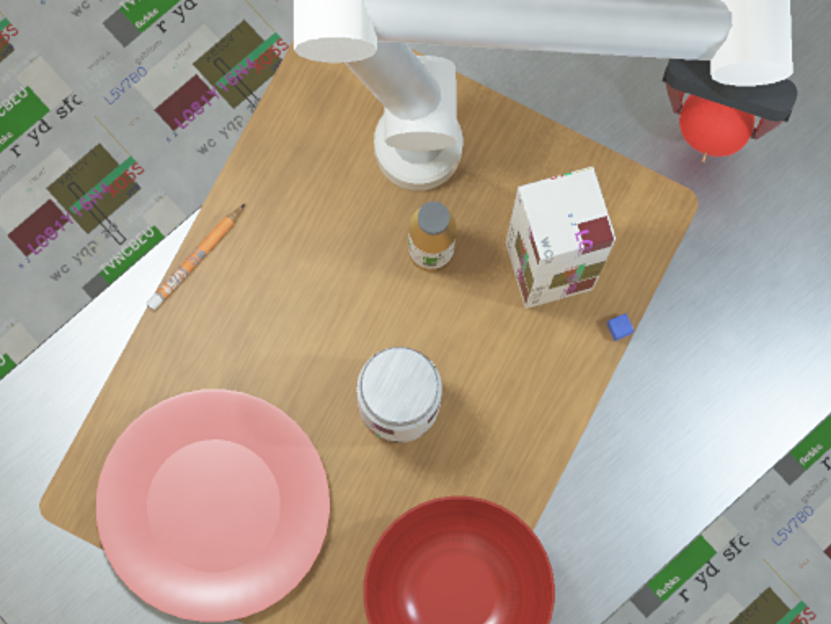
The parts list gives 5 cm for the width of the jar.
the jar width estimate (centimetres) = 5
